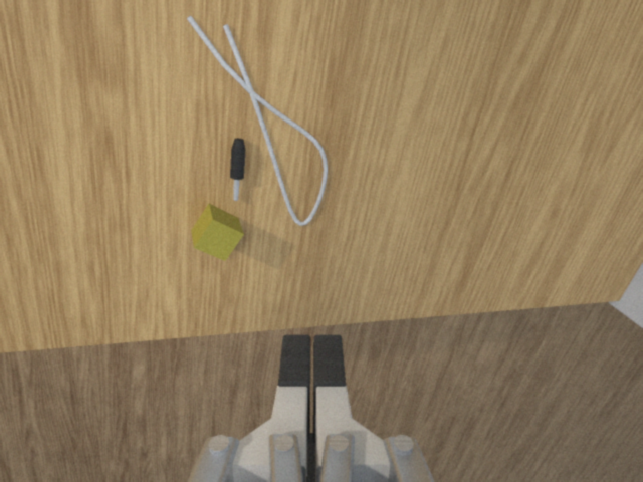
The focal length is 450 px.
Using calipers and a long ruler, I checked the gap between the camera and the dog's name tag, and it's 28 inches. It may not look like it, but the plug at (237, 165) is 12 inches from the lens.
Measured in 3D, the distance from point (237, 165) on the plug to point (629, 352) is 85 inches.
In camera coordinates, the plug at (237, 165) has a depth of 12 inches.
